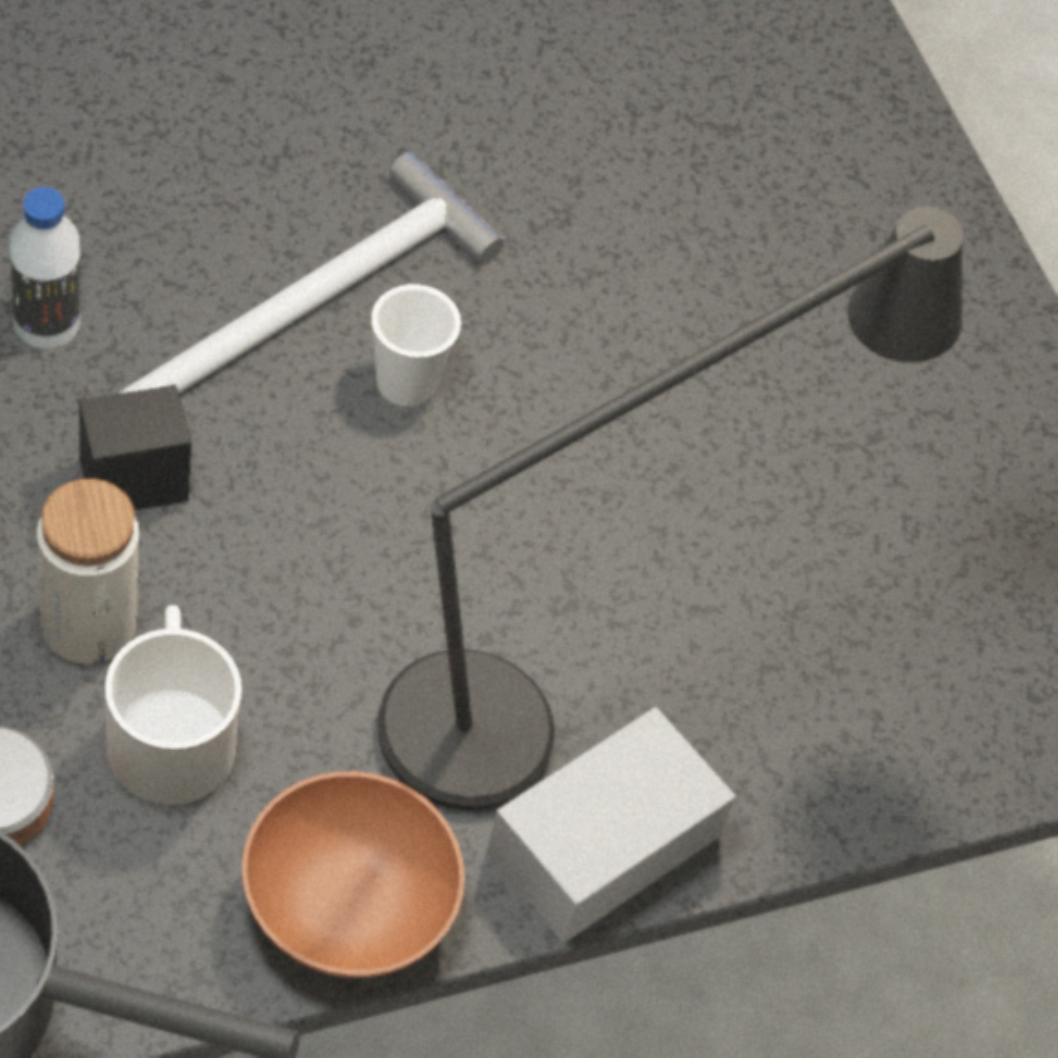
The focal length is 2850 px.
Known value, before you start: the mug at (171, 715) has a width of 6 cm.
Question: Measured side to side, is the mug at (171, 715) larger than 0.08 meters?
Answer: no

